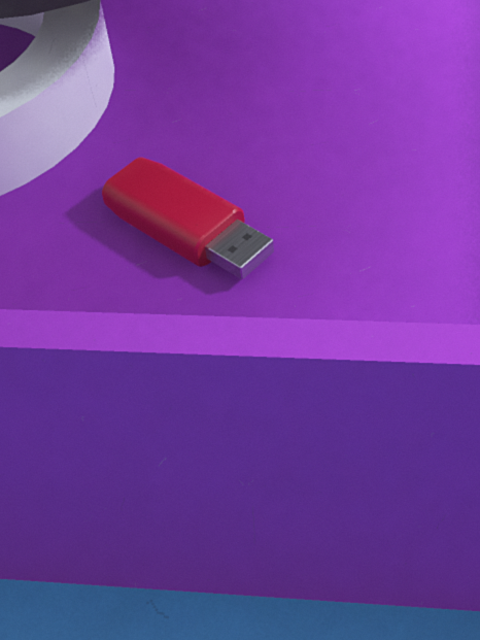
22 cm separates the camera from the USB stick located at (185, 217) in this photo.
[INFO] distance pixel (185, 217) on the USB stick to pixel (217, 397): 8.7 cm
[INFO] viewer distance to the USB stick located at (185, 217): 22 cm
